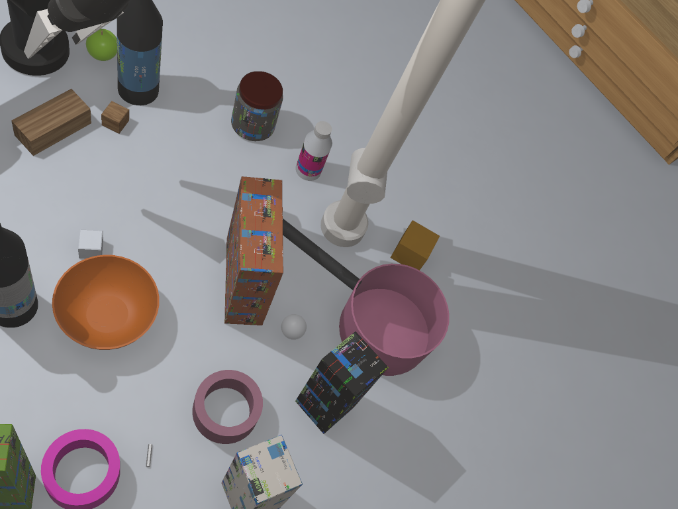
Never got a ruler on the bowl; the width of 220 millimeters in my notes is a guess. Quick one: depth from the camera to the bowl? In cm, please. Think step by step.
Real span ~ 16.1 cm
Opposite edges: (52, 302), (159, 302)
Span in pixels = 159 - 52 = 107 px
Focal length ~ 790 px
Depth = focal length * real span / span in pixels = 790 * 16.1 / 107 = 118.9 cm
